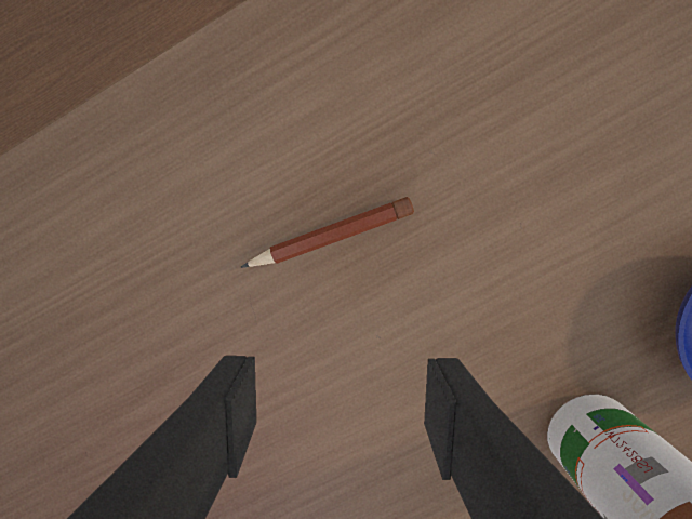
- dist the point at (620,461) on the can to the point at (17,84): 44.3 in.
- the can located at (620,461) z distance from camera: 8 in.
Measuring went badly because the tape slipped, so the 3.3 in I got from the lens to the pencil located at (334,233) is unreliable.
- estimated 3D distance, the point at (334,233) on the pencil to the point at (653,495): 7.7 in.
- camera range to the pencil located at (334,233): 9.1 in.
